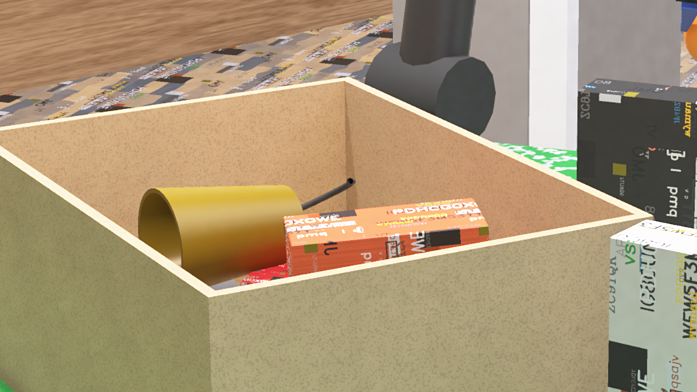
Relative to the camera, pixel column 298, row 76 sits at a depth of 5.69 meters.
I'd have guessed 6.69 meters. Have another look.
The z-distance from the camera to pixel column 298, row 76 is 5.69 meters.
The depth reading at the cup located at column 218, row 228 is 1.64 meters.
